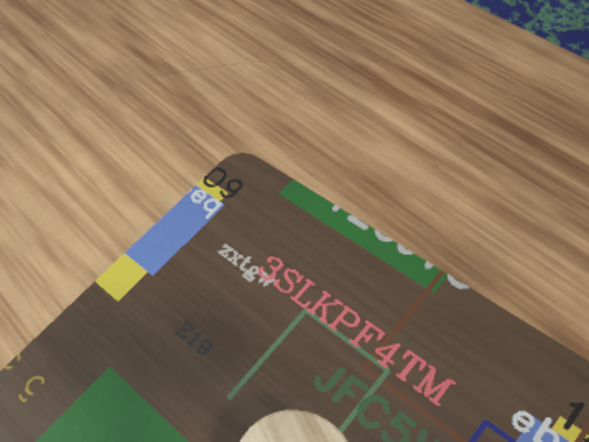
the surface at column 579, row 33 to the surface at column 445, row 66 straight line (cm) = 159
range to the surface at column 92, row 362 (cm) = 19.2
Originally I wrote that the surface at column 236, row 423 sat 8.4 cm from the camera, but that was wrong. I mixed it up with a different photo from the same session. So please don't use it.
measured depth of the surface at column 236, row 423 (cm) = 18
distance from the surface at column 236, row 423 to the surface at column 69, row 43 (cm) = 24.6
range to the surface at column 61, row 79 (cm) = 28.5
